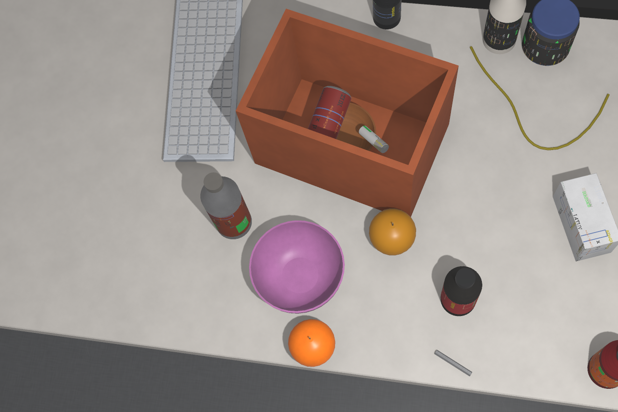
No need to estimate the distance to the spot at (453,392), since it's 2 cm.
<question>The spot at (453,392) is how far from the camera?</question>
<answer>It looks closer to 2.01 meters, so I'd double-check that 2 cm.</answer>
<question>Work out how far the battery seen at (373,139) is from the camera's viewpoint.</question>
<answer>1.52 meters.</answer>
